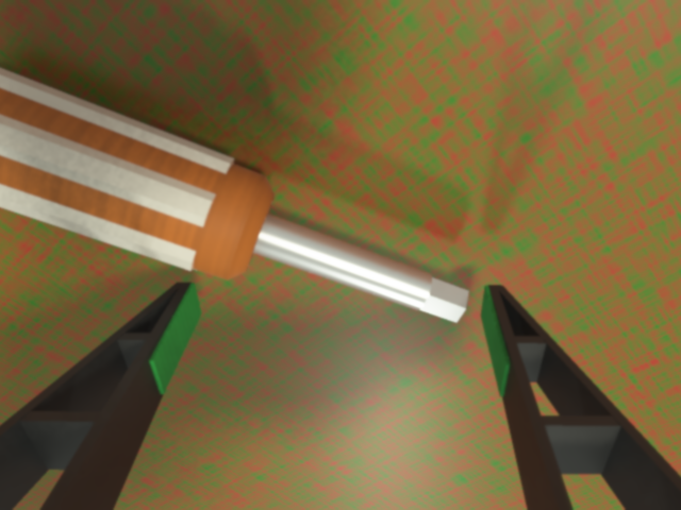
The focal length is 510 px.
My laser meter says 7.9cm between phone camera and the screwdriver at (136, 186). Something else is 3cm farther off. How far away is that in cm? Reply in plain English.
Going by the figure you gave, it's 10.9cm.
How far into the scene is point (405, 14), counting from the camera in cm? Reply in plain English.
Relative to the camera, point (405, 14) sits at a depth of 8cm.
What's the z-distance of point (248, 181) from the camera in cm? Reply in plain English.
The distance between the lens and point (248, 181) is 8.5cm.
